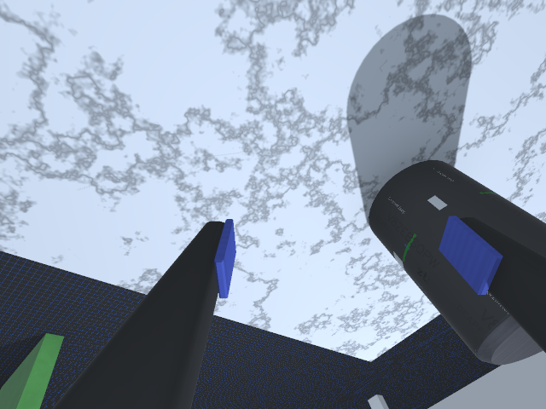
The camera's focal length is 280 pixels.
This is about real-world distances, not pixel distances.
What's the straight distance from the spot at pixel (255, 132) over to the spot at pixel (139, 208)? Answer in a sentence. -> The 3D distance between the spot at pixel (255, 132) and the spot at pixel (139, 208) comes to 80 millimeters.
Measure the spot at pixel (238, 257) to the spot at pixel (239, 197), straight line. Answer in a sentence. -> The vector from the spot at pixel (238, 257) to the spot at pixel (239, 197) has a length of 54 millimeters.
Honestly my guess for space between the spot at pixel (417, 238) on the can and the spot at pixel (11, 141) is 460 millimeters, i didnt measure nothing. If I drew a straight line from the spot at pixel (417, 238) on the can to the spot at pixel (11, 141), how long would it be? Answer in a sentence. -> The straight-line distance between the spot at pixel (417, 238) on the can and the spot at pixel (11, 141) is 214 millimeters.
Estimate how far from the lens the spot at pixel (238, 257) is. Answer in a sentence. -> The z-distance from the camera to the spot at pixel (238, 257) is 209 millimeters.
